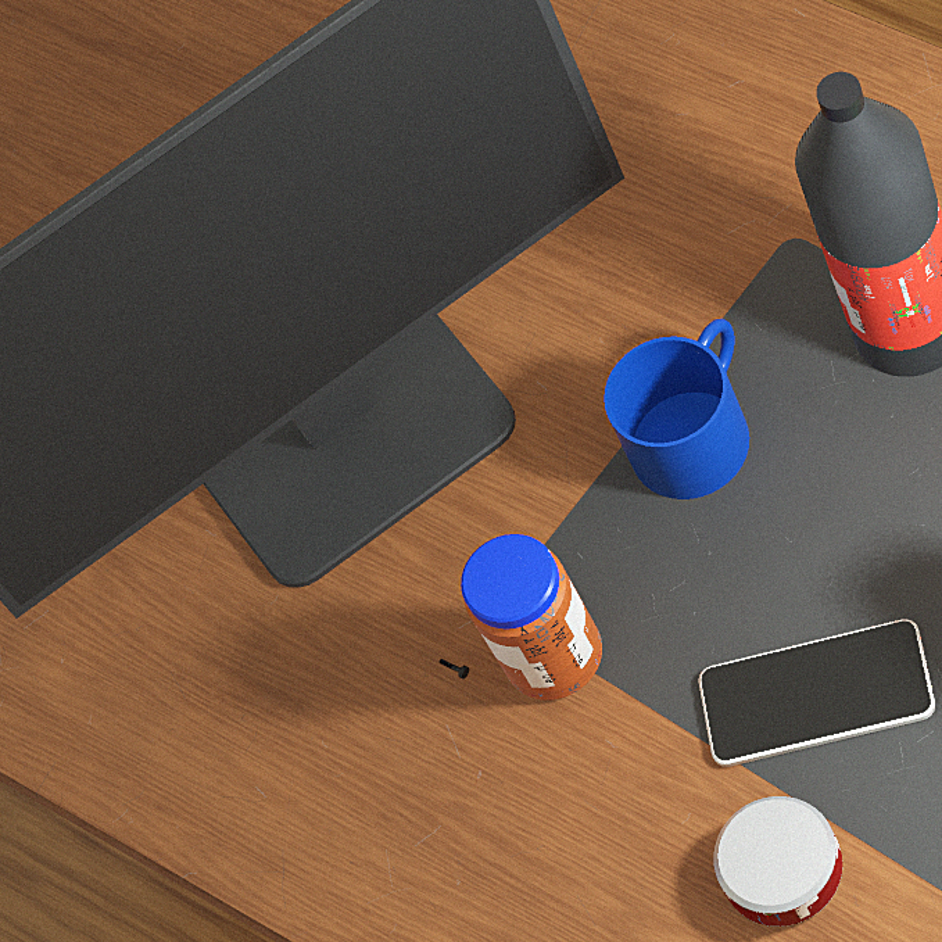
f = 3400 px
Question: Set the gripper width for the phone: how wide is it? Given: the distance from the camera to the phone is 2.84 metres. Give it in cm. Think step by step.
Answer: Depth = 284.0 cm (from the question)
Opposite edges: (803, 644), (827, 743)
Size in pixels = √((827 − 803)² + (743 − 644)²) = 102 px
Actual size = depth × size in pixels ÷ focal length = 284.0 × 102 ÷ 3400 = 8.5 cm
